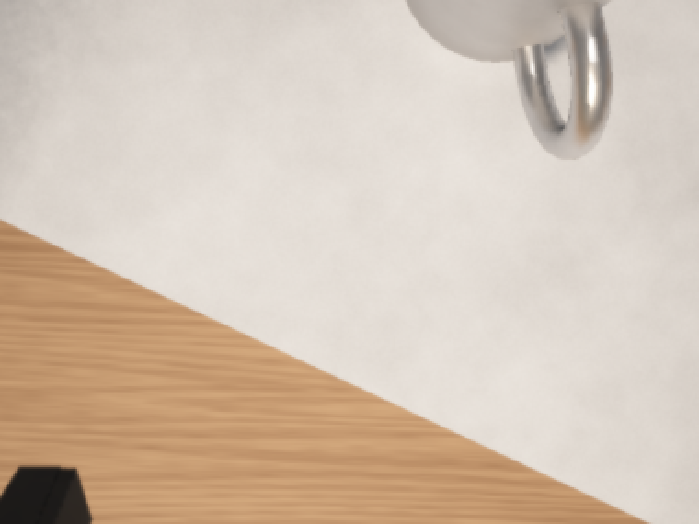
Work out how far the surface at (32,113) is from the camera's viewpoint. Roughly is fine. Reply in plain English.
Approximately 29 cm.
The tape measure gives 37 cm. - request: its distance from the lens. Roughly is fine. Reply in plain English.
Using the given value, 37 cm.
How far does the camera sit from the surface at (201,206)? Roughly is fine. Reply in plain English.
37 cm.
